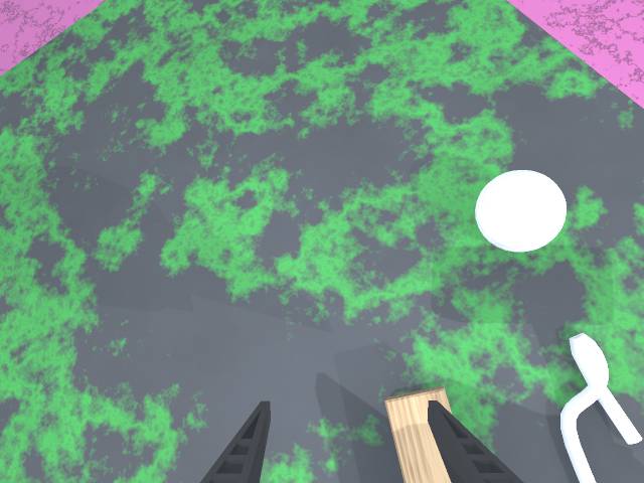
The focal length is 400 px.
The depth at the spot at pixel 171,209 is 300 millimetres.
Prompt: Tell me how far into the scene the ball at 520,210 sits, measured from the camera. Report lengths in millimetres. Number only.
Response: 201

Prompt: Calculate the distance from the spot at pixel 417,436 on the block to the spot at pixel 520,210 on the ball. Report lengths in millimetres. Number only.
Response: 122

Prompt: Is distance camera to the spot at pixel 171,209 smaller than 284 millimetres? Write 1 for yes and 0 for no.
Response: 0

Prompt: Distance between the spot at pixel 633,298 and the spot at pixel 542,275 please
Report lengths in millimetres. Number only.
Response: 45

